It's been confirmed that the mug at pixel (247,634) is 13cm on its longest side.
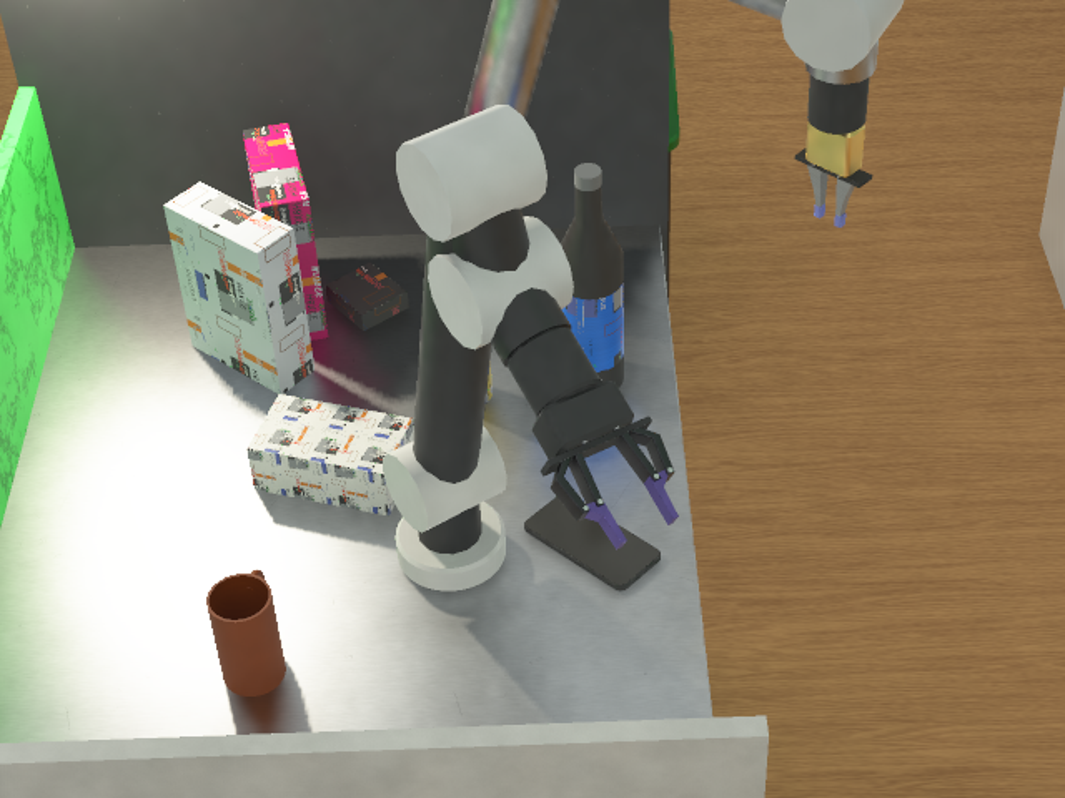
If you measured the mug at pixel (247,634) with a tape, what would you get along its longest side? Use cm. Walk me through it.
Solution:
Actual span ~ 13.0 cm (given)
Answer: 13.0 cm
